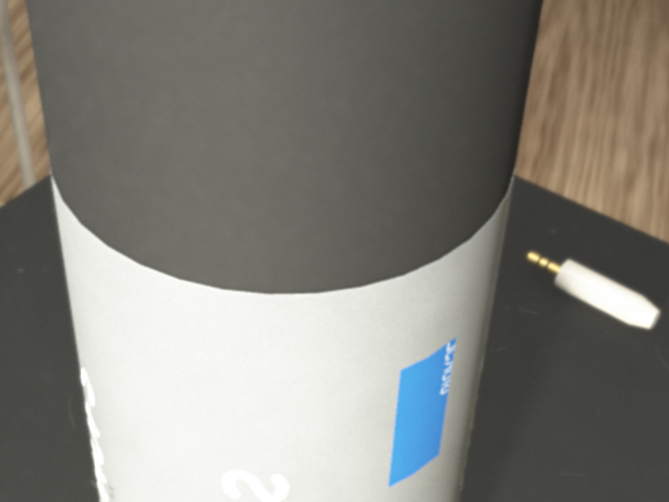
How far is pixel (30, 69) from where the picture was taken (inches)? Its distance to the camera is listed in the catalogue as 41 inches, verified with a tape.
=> 41 inches.
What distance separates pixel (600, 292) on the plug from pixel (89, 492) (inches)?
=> 6.9 inches.
